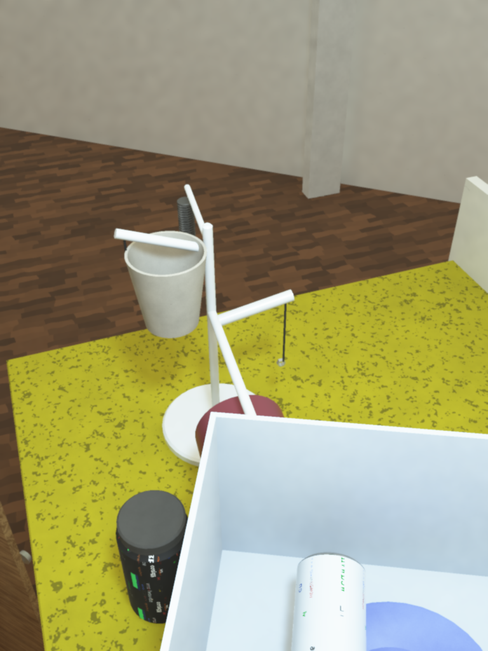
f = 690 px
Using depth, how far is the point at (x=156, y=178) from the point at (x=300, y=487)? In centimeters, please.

The segment joining the point at (x=156, y=178) and the point at (x=300, y=487) has a length of 289.2 centimetres.

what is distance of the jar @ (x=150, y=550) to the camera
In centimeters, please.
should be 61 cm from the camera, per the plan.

The depth at the jar @ (x=150, y=550) is 62.9 centimetres.

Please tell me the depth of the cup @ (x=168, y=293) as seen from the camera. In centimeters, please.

The depth at the cup @ (x=168, y=293) is 69.8 centimetres.

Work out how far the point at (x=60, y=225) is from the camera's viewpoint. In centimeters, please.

The camera sees the point at (x=60, y=225) at a depth of 306.2 centimetres.

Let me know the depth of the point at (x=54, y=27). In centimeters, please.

Seen from the camera, the point at (x=54, y=27) lies at a depth of 338.7 centimetres.

